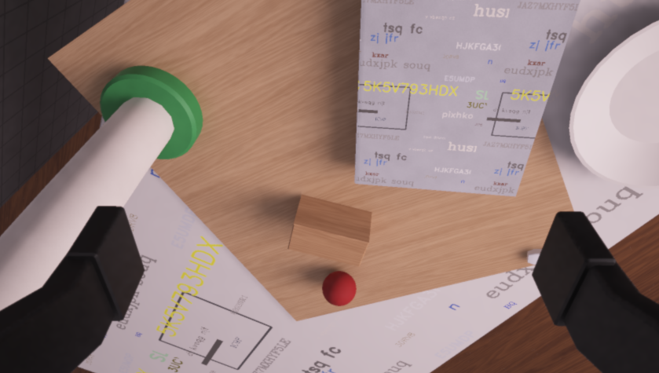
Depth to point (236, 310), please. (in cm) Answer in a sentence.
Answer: The depth is 63.2 cm.
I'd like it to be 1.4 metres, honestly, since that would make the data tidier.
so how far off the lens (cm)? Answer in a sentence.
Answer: I'd estimate 63.2 cm.
